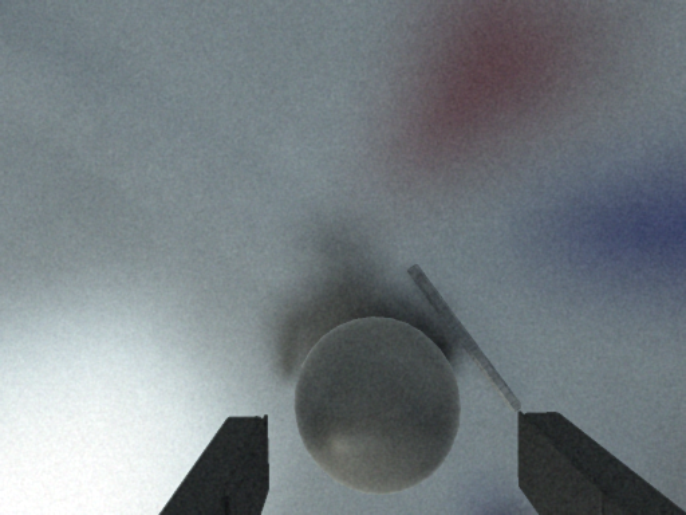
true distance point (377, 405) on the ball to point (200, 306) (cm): 9
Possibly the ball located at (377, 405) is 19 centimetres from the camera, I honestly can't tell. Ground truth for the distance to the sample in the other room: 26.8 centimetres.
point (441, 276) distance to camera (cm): 15.9
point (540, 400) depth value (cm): 16.2
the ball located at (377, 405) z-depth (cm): 10.5
